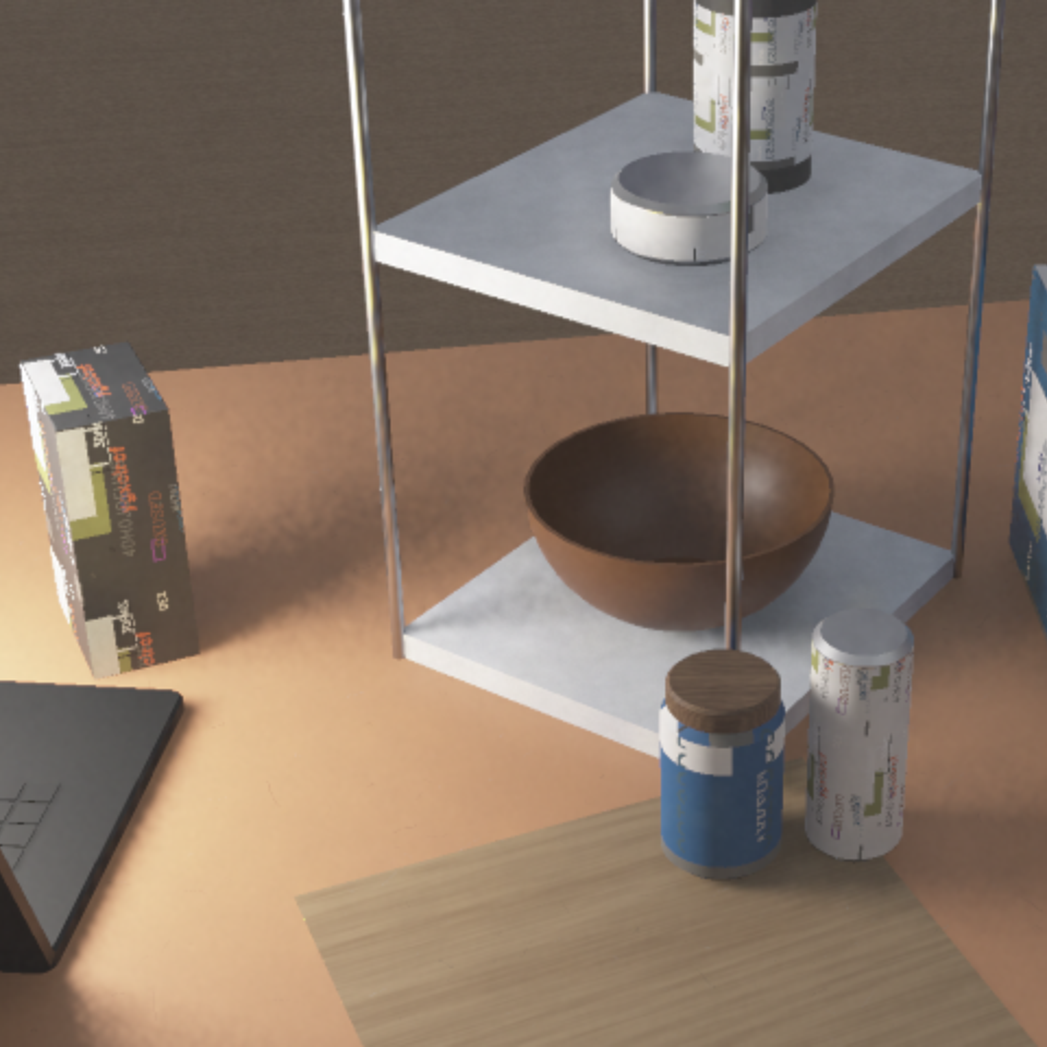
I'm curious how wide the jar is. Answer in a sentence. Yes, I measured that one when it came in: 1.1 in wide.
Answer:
The span of the jar from edge to edge is 1.1 in.
